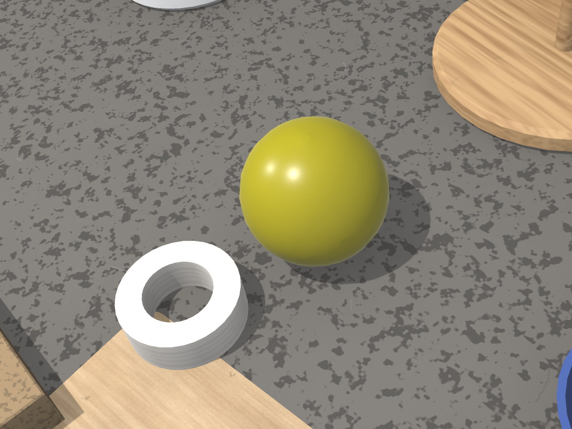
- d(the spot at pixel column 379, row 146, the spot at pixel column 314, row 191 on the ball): 105 millimetres
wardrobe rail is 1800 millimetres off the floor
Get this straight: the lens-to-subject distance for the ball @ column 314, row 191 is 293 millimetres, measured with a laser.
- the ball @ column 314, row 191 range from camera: 293 millimetres
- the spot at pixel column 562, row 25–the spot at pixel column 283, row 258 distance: 200 millimetres
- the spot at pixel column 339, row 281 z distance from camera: 334 millimetres
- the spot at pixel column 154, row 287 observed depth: 331 millimetres
